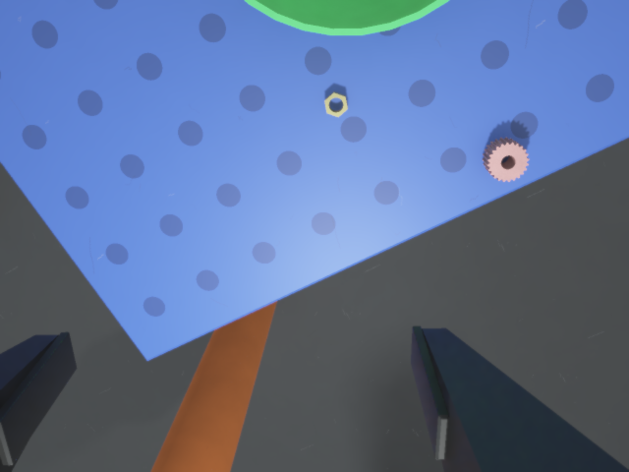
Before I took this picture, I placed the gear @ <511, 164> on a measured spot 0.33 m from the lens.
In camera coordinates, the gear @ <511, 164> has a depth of 0.33 m.
